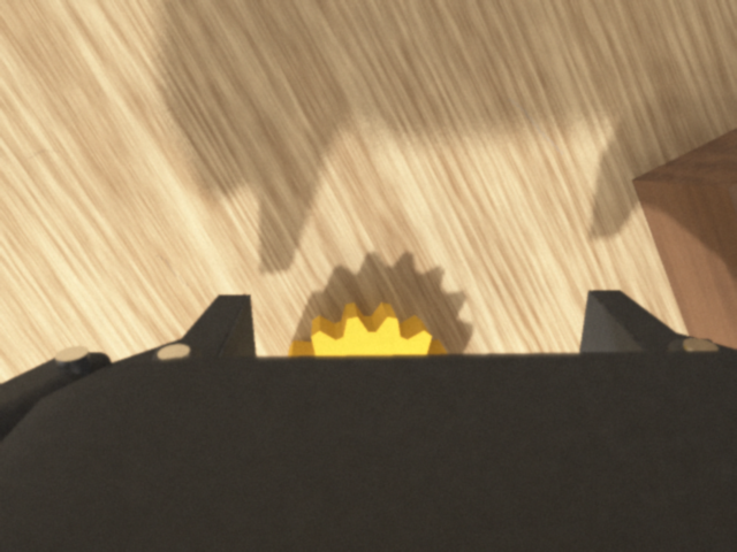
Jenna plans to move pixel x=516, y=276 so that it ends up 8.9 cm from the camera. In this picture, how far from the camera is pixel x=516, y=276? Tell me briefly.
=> Pixel x=516, y=276 sits about 13.6 cm away.
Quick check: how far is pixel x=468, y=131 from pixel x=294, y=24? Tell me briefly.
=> Roughly 4.4 cm in a straight line.
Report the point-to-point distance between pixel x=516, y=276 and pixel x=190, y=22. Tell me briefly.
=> Roughly 9.2 cm.
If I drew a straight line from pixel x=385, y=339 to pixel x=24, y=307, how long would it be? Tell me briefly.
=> approx 8.1 cm
